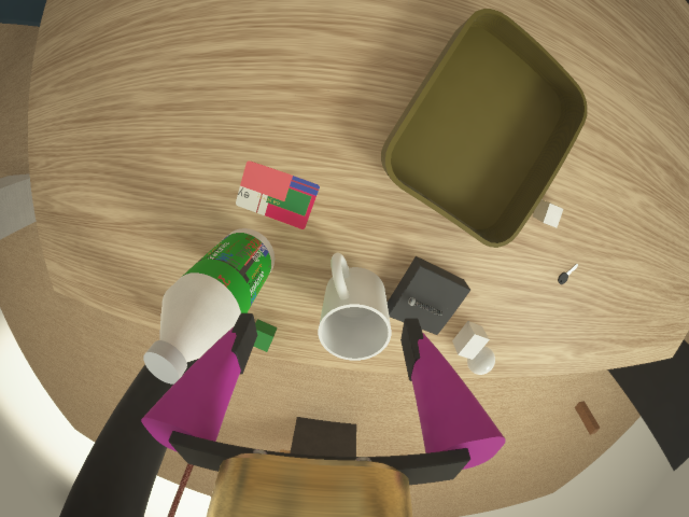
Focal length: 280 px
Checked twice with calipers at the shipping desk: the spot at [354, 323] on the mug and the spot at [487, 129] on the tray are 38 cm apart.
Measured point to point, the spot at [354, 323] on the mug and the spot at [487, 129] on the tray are 38 cm apart.
